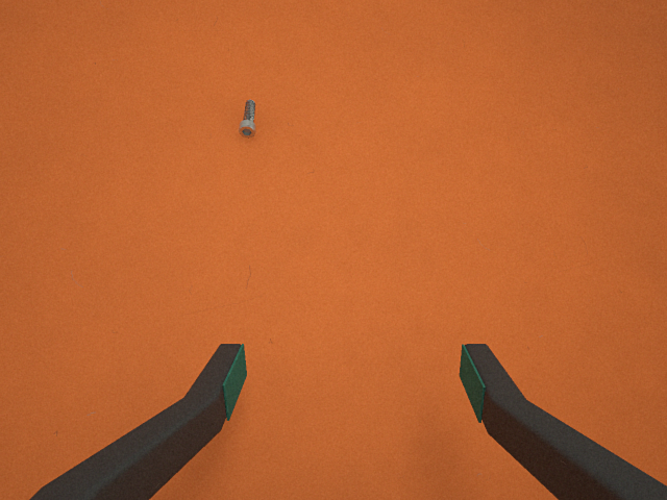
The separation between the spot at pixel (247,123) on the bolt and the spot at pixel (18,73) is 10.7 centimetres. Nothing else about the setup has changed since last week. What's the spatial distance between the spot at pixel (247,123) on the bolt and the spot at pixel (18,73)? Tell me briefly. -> From what you told me, 10.7 centimetres.
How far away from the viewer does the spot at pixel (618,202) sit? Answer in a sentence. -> The camera is 23.3 centimetres from the spot at pixel (618,202).
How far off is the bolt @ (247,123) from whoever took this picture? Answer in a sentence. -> The camera is 19 centimetres from the bolt @ (247,123).
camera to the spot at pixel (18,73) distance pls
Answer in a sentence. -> That's 18.6 centimetres.
